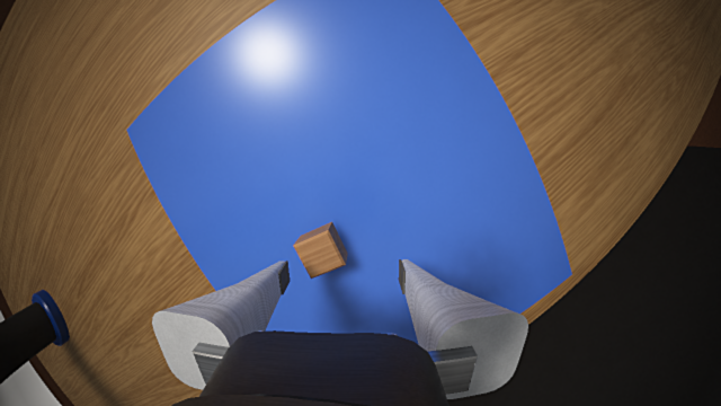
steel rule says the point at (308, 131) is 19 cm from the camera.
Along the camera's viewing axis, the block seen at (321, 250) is 17.7 cm out.
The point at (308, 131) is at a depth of 19 cm.
